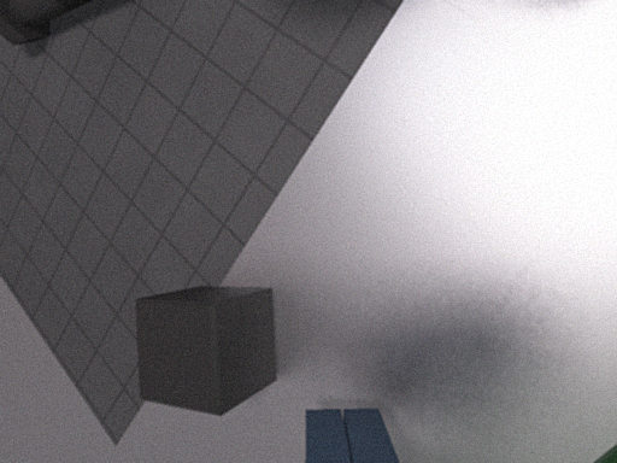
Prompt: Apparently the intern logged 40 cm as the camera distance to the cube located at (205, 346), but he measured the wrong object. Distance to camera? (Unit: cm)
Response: about 13.3 cm

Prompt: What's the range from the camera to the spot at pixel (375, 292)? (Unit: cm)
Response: about 14.5 cm

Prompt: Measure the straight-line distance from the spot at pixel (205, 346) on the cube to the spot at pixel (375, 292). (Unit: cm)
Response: about 6 cm

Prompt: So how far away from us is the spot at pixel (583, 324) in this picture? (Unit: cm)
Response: about 11.7 cm

